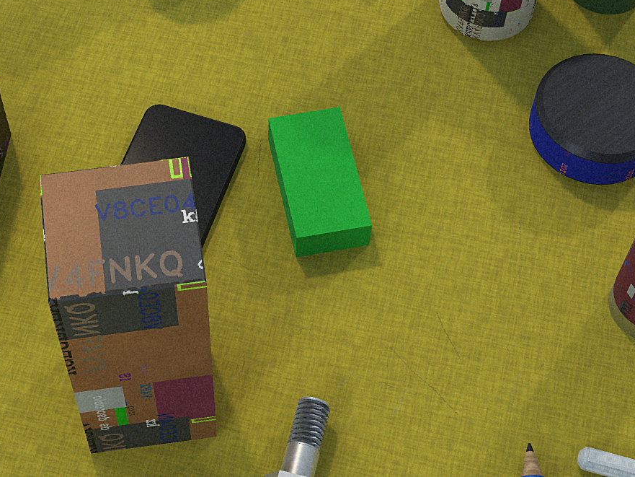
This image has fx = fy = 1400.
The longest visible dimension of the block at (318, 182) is 9.4 centimetres.
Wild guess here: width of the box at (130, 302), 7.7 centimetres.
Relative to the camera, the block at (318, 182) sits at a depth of 88.6 centimetres.
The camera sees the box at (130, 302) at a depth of 66.2 centimetres.
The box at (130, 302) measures 7.4 centimetres across.
